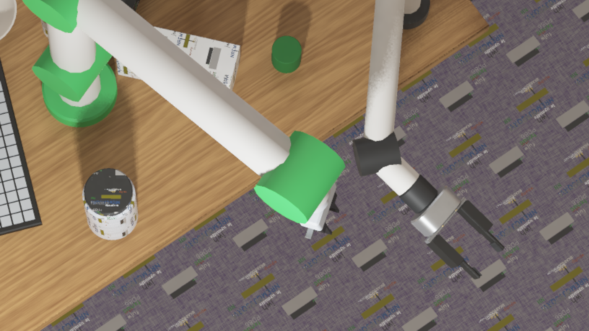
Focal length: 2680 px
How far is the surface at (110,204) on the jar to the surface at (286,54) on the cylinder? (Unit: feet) That's roughly 1.3 feet.
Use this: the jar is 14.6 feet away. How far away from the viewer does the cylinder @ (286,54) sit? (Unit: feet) The depth is 15.3 feet.
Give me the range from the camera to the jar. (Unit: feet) From what you told me, 14.6 feet.
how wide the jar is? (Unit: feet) 0.3 feet
